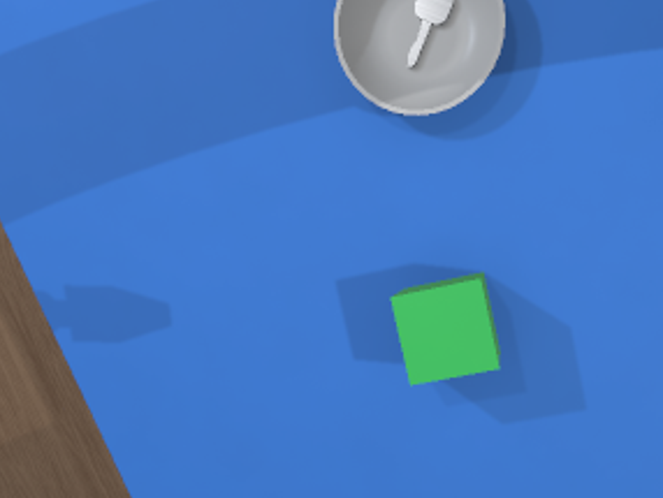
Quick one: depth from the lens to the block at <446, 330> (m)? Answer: ~0.358 metres.
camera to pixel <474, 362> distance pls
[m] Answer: ~0.354 metres.
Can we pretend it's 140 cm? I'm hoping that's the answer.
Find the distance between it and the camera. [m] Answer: ~0.354 metres.
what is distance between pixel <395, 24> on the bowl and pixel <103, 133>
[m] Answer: ~0.209 metres.
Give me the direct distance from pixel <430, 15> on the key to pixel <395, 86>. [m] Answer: ~0.046 metres.
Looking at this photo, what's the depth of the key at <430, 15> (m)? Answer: ~0.398 metres.
